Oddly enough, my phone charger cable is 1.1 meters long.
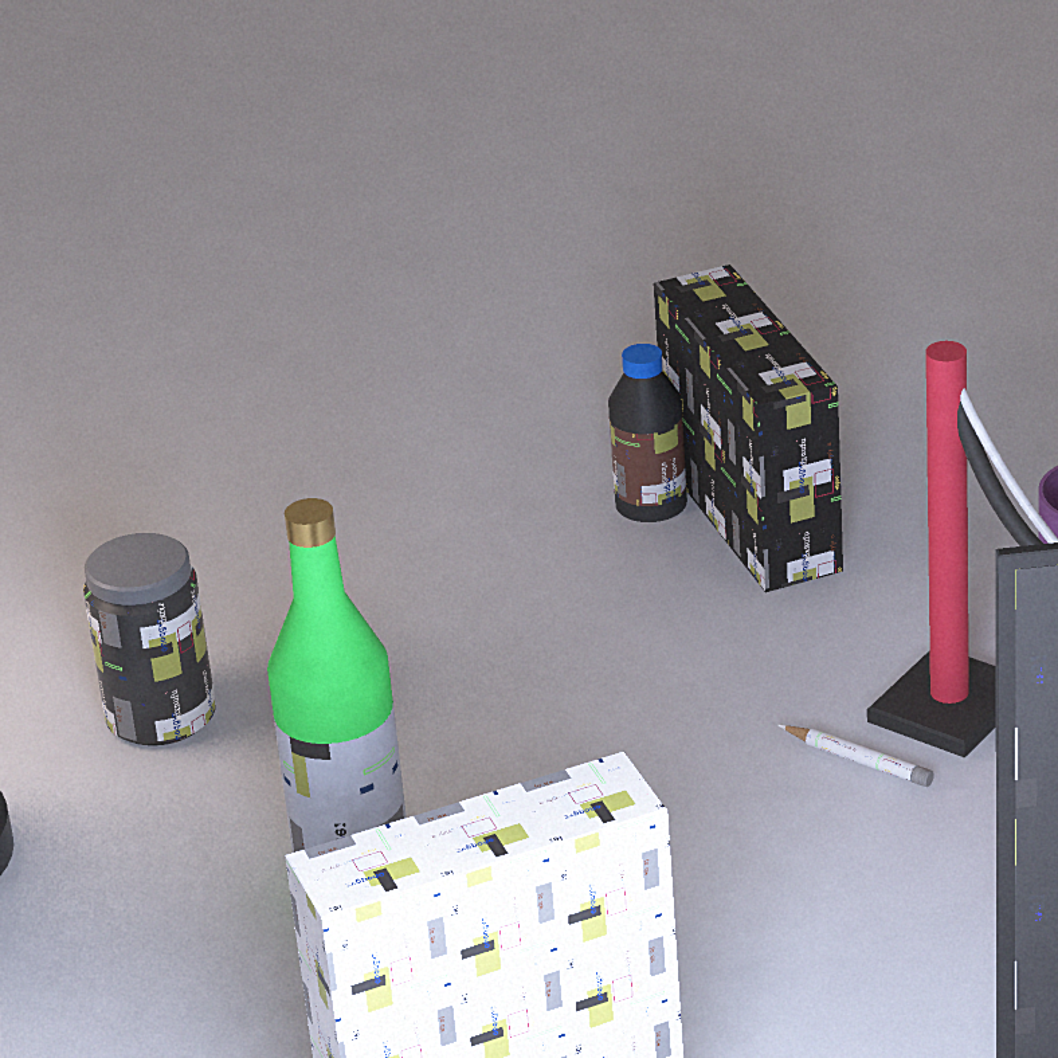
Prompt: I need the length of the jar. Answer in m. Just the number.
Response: 0.15

